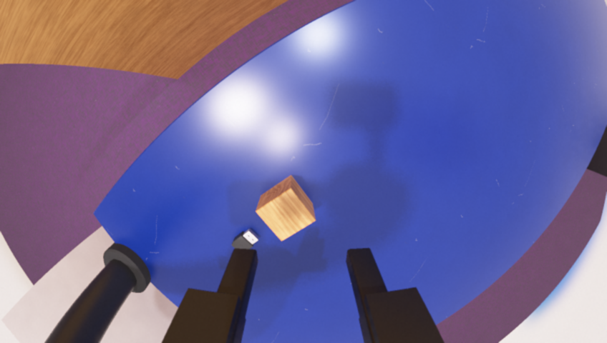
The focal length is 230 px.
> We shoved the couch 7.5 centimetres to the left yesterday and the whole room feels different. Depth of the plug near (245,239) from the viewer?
24.8 centimetres, roughly.
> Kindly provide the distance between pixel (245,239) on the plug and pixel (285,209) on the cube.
7.9 centimetres
